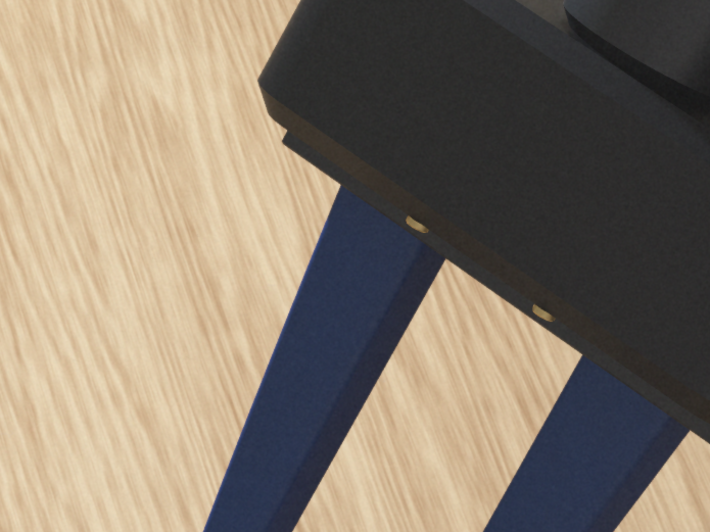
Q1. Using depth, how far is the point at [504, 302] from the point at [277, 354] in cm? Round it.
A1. 143 cm

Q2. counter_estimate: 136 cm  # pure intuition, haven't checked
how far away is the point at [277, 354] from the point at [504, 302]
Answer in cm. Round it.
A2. 143 cm

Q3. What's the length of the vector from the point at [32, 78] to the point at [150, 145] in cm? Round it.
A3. 8 cm

